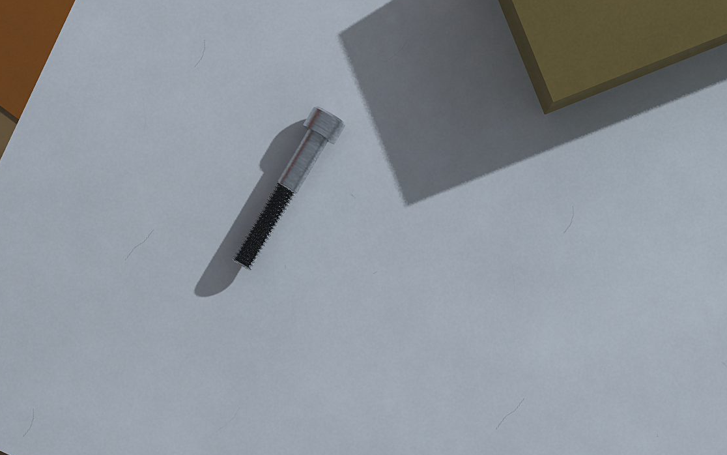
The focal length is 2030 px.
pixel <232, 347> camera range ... 51 cm
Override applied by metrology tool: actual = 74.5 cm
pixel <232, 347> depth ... 74.5 cm
